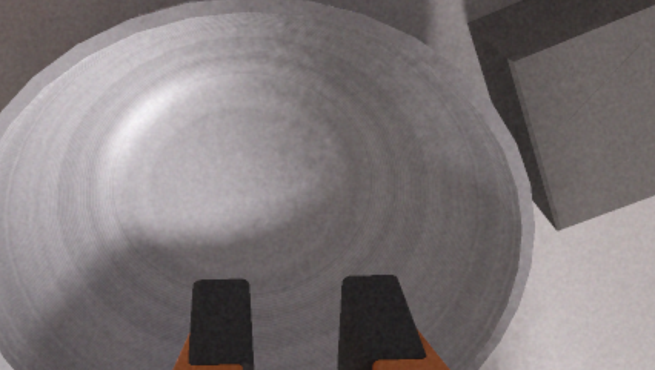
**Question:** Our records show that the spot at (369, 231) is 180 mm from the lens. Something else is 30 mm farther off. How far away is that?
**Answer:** 210 mm

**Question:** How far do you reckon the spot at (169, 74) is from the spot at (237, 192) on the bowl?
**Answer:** 37 mm

